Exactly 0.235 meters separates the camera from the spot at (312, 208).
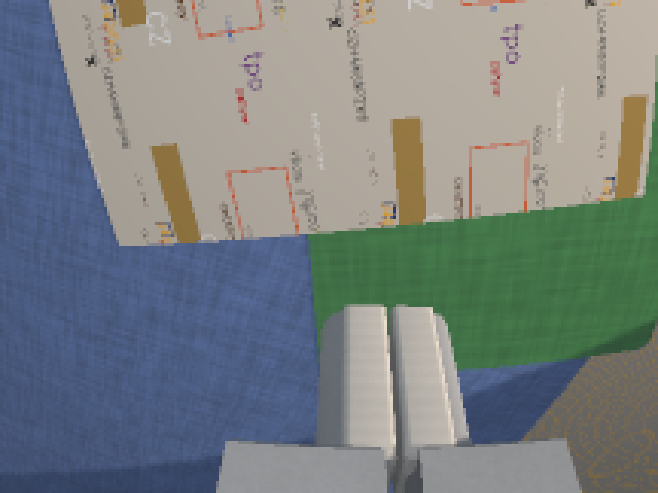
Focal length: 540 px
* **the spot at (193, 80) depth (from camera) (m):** 0.205
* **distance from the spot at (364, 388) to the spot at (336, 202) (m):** 0.173
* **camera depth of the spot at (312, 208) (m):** 0.235
